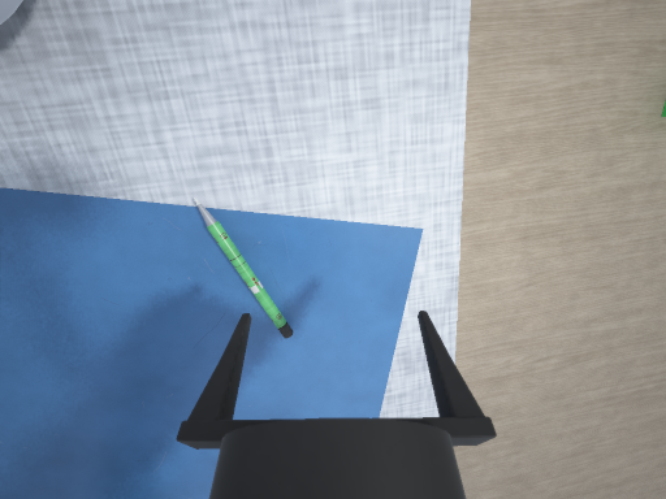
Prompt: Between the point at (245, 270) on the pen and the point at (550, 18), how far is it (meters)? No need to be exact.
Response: approximately 1.15 metres

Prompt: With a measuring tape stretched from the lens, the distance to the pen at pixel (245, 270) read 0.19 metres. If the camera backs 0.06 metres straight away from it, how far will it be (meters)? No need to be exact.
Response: 0.25 metres

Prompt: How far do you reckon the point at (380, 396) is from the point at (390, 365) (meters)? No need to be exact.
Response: approximately 0.04 metres

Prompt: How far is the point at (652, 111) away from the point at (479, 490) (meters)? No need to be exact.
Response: approximately 1.9 metres

